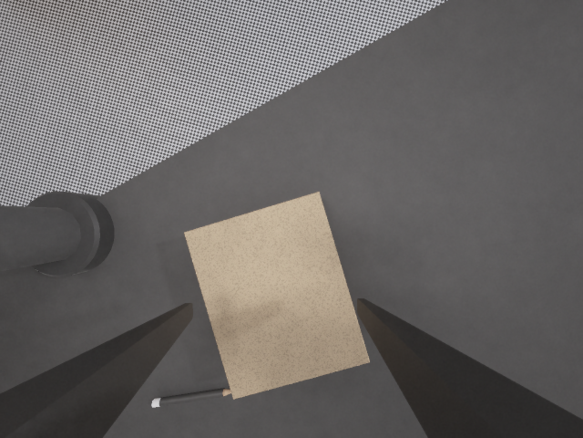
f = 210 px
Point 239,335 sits 0.19 meters from the camera.
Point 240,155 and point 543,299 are 0.35 meters apart.
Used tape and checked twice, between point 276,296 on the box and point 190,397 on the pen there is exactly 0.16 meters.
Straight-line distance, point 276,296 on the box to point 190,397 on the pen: 0.16 meters.
